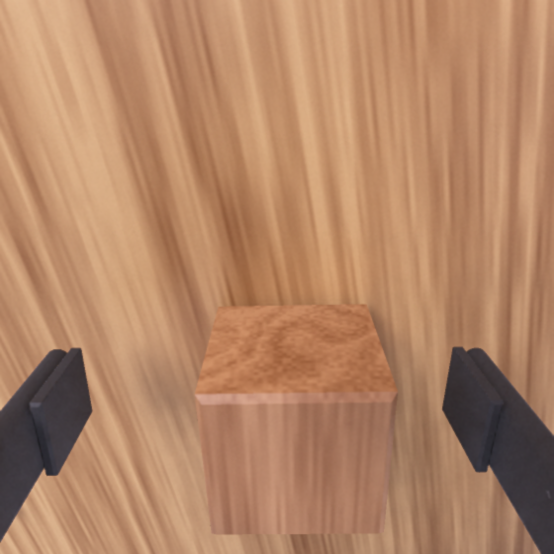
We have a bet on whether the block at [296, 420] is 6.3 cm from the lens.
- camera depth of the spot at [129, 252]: 10.8 cm
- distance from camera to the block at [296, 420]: 8.2 cm
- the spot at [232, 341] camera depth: 9.7 cm
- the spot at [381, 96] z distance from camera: 9.4 cm
